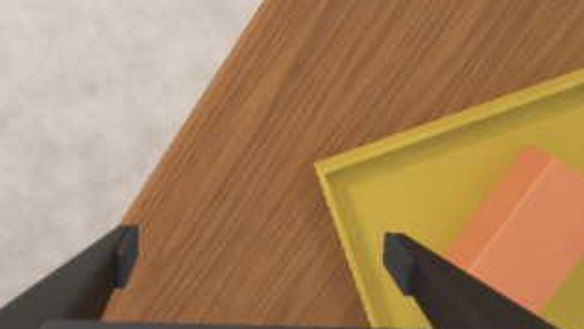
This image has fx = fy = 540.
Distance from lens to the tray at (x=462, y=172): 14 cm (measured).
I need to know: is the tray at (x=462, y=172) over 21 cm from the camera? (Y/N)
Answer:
N
